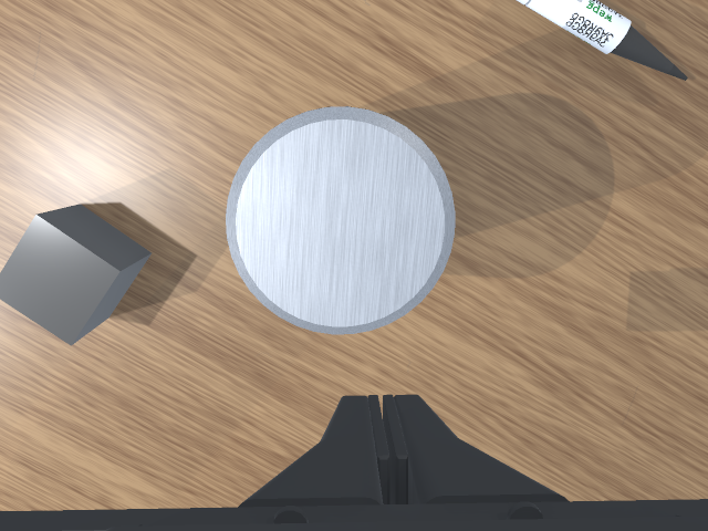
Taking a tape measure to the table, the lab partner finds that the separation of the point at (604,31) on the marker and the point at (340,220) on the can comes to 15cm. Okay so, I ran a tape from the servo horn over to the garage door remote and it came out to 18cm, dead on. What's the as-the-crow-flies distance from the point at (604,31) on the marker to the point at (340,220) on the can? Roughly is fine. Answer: That's given as 15cm.
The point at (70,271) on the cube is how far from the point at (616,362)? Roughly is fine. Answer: It comes to 25cm.
